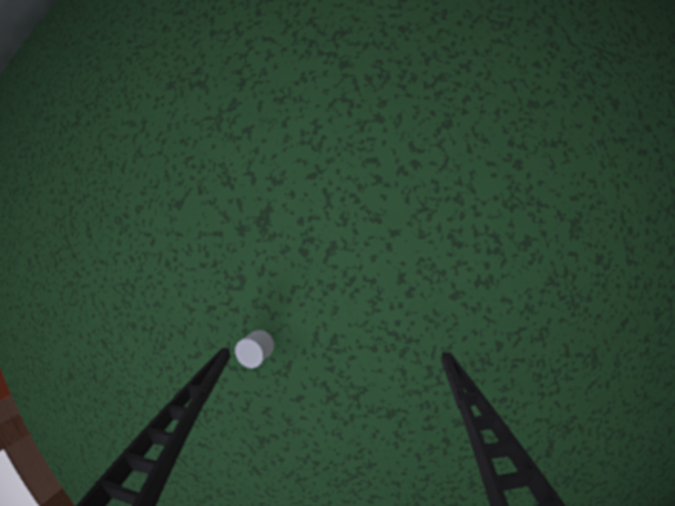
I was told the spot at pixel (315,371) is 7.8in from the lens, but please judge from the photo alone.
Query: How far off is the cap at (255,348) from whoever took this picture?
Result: 7.4in
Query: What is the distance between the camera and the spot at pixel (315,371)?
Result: 8in
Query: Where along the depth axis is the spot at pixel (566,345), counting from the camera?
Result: 6.8in
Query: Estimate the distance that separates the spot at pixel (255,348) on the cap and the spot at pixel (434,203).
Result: 5.4in
